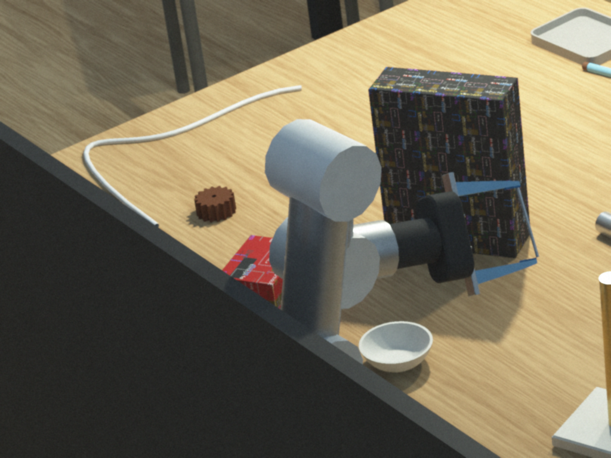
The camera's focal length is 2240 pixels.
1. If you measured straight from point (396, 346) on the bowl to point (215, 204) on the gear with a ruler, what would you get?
Roughly 0.4 m.
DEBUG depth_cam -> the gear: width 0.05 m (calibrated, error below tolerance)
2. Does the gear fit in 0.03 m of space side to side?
No.
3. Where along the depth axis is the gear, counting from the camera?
Roughly 2.84 m.
